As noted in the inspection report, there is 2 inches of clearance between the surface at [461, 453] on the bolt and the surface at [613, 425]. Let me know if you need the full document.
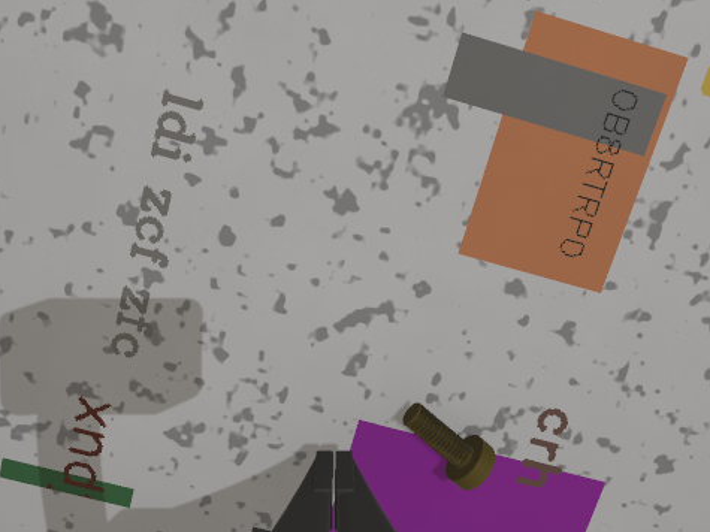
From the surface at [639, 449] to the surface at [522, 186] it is 4 inches.
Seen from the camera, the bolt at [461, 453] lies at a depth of 6 inches.
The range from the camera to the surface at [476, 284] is 6 inches.
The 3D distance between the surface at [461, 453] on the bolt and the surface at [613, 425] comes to 2 inches.
